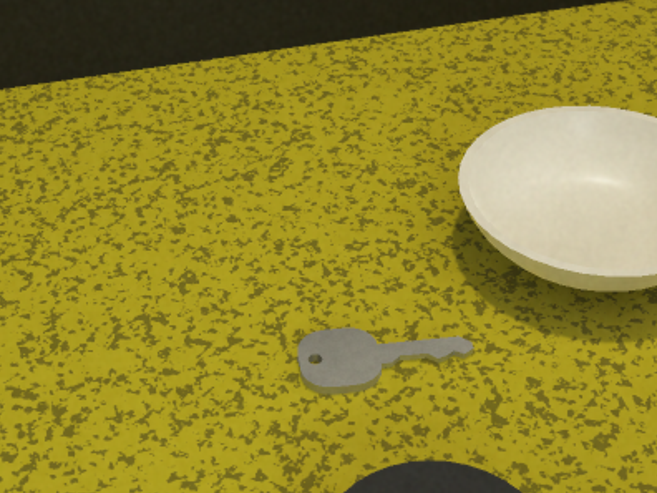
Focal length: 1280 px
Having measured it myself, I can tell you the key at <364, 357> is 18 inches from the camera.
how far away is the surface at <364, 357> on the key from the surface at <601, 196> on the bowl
5.3 inches
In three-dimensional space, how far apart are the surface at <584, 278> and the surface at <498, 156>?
3.3 inches
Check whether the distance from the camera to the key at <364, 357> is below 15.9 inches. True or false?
false
